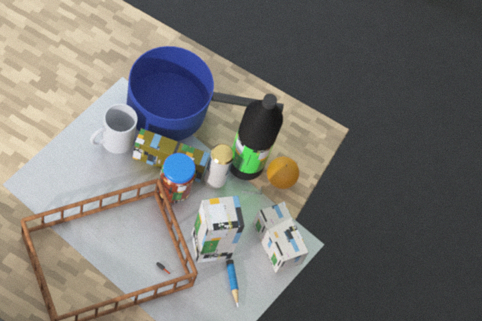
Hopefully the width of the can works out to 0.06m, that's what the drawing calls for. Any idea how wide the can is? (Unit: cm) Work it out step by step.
Distance from the camera ≈ 243.9 cm
Opposite edges: (208, 162), (229, 169)
Apparent span = √((229 − 208)² + (169 − 162)²) = 22 px
Focal length ≈ 1080 px
True span = distance from the camera × apparent span / focal length = 243.9 × 22 / 1080 = 5.0 cm
